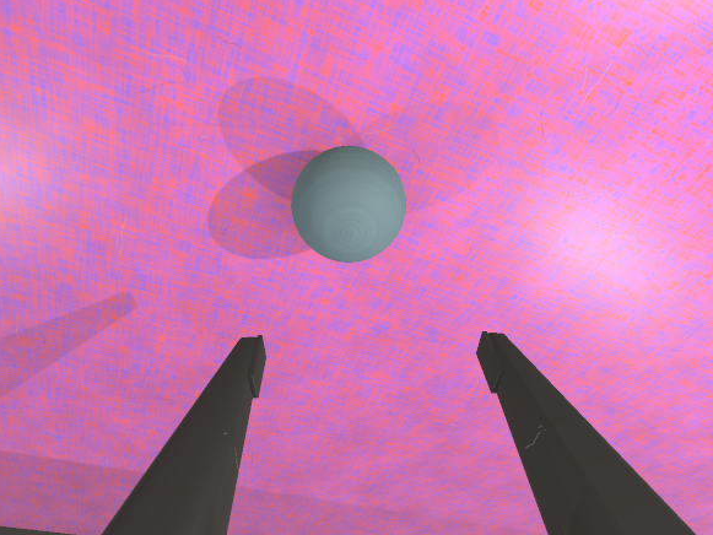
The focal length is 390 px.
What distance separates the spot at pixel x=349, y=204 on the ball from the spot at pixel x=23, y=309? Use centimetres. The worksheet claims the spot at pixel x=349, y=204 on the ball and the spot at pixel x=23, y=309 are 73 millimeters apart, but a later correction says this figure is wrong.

approximately 29.1 centimeters

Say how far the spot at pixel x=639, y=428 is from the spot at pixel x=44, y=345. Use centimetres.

approximately 60.3 centimeters

